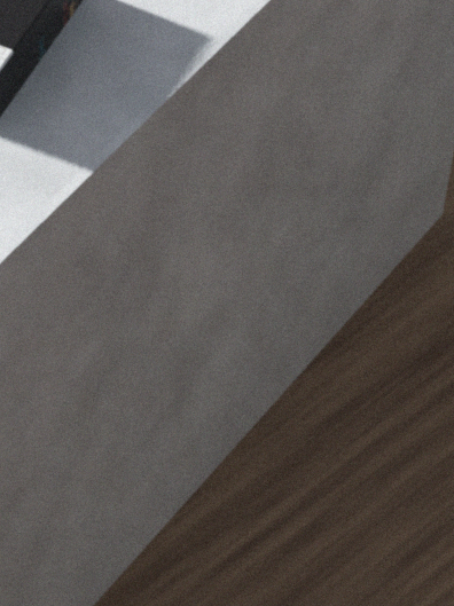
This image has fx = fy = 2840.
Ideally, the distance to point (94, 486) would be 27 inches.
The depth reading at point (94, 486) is 48 inches.
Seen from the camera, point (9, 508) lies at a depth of 46 inches.
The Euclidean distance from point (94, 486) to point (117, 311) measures 4 inches.
